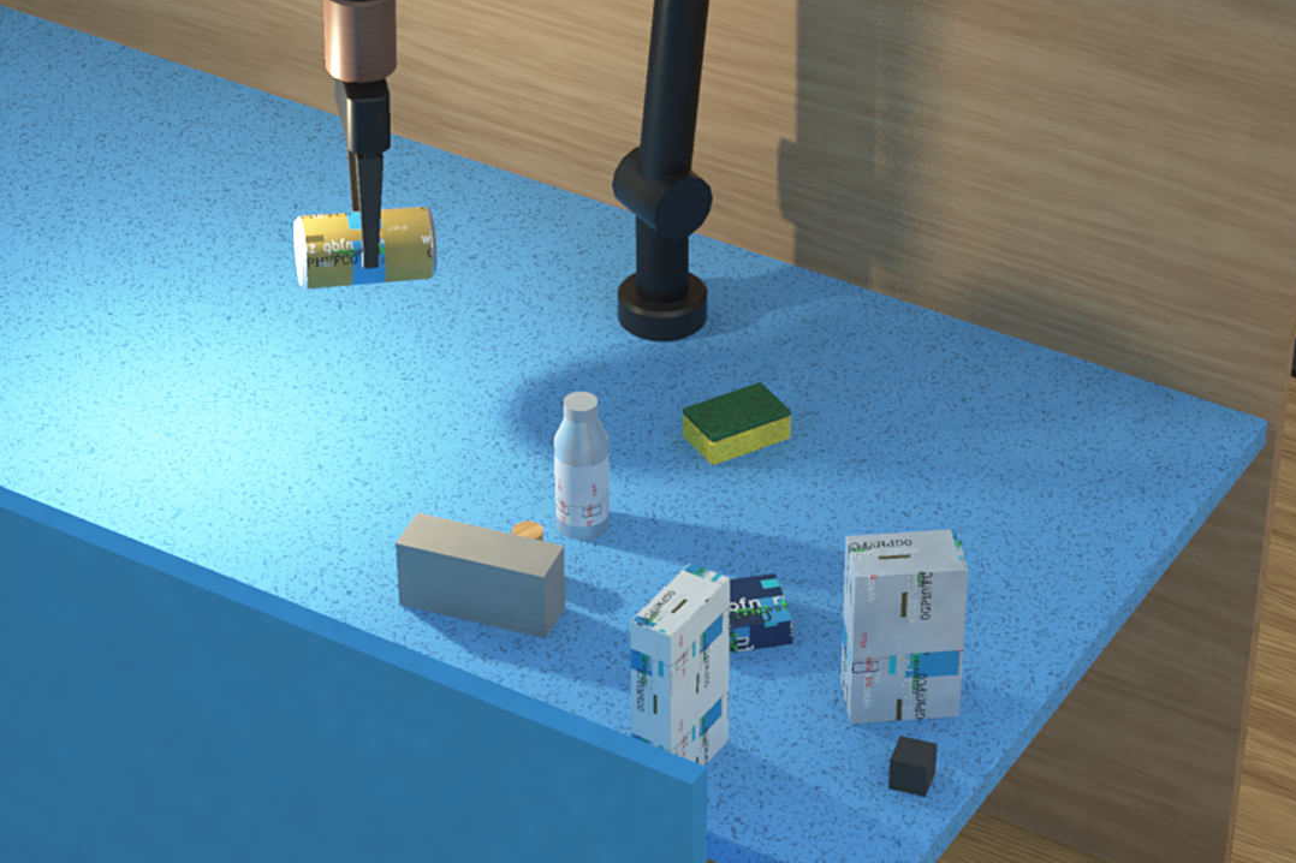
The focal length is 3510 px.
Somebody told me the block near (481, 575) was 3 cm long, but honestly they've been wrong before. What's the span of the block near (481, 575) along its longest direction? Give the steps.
Depth ≈ 304.2 cm
Endpoints: (396, 555), (564, 594)
Span in pixels = √((564 − 396)² + (594 − 555)²) = 172 px
Actual span = depth × span in pixels / focal length = 304.2 × 172 / 3510 = 14.9 cm
